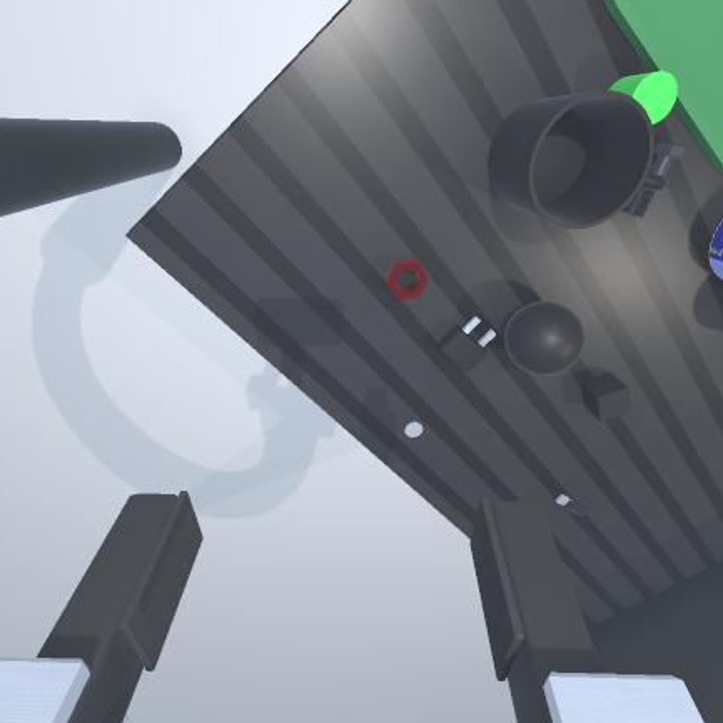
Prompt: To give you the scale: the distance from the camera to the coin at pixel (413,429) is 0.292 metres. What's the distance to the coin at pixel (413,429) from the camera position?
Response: 0.292 metres.

